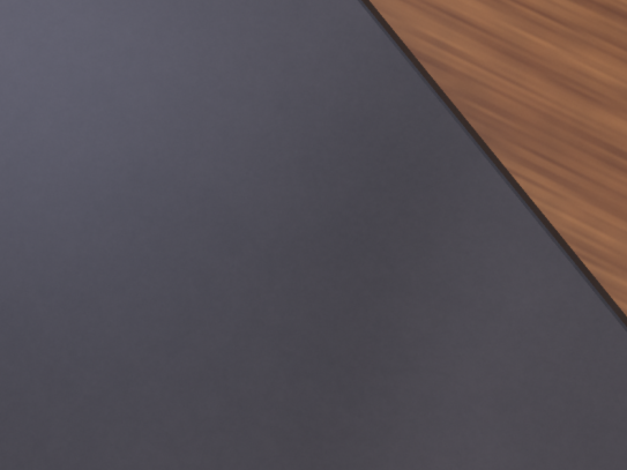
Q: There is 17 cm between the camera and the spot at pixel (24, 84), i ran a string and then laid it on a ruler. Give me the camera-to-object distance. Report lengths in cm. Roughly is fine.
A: 17 cm
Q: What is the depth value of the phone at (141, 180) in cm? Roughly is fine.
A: 17 cm
